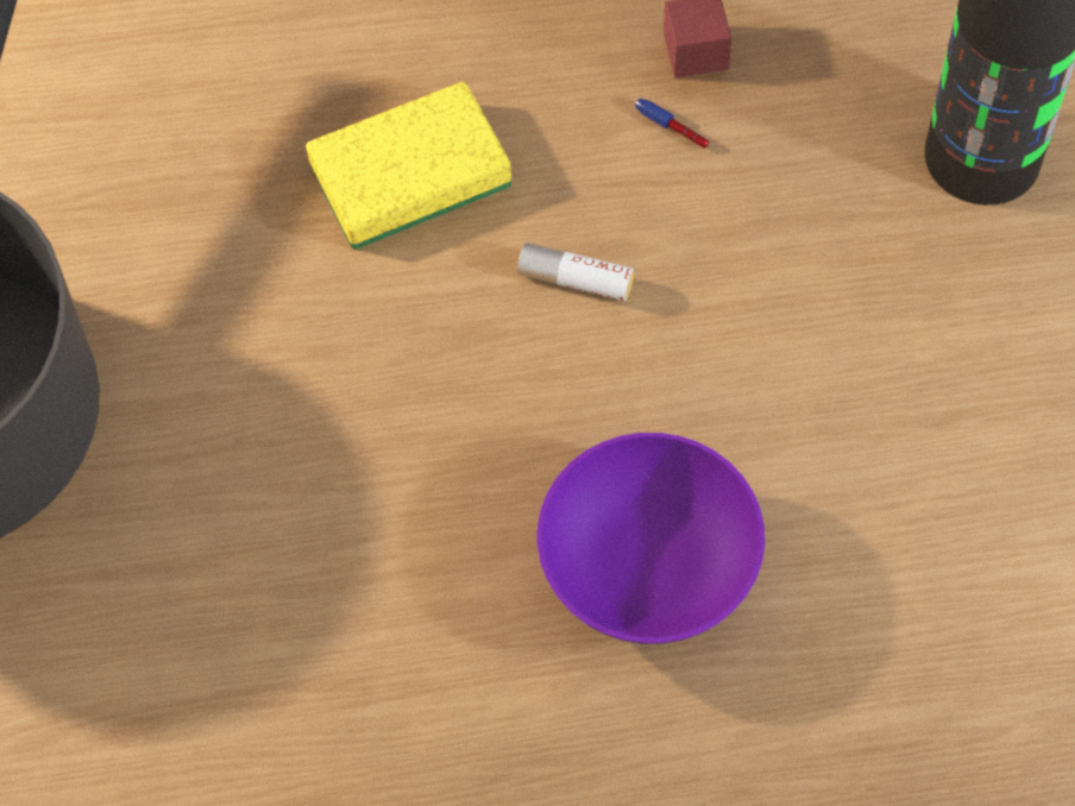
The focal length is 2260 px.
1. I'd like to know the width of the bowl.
About 0.13 m.
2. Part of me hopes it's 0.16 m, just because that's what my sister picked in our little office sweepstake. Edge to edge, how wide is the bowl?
About 0.13 m.
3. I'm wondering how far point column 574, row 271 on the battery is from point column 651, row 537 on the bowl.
About 0.18 m.
